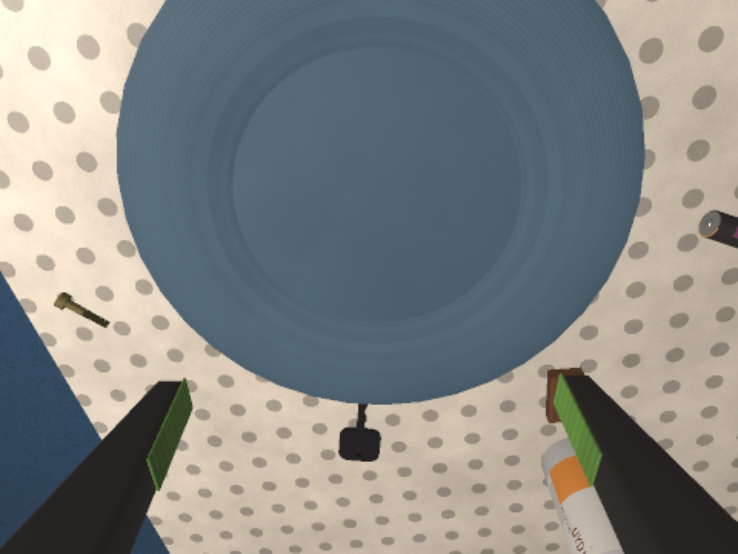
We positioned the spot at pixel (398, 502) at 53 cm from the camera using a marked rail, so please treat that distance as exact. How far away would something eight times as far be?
424 cm
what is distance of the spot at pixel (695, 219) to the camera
~37.4 cm
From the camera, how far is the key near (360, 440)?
~48.2 cm
